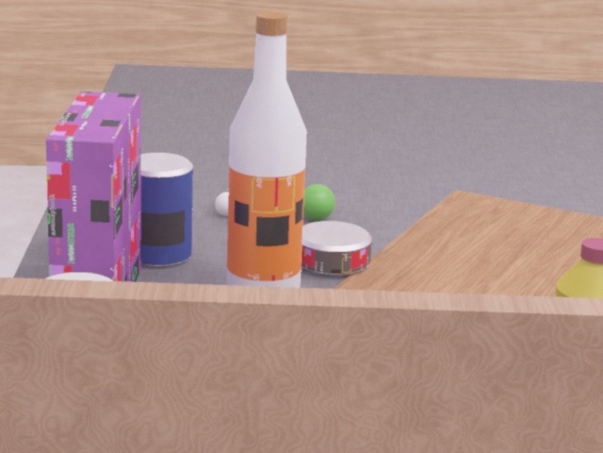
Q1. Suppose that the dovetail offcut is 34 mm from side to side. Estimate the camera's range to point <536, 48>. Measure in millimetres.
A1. 4446 mm.

